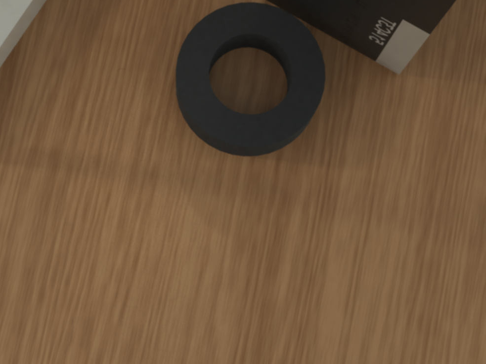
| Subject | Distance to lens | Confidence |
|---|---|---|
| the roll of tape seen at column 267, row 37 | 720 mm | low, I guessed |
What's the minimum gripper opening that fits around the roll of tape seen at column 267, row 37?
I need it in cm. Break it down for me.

Distance ≈ 43.4 cm
Opposite edges: (175, 79), (325, 79)
Apparent span = 325 - 175 = 150 px
Focal length ≈ 1130 px
True span = distance * apparent span / focal length = 43.4 * 150 / 1130 = 5.8 cm
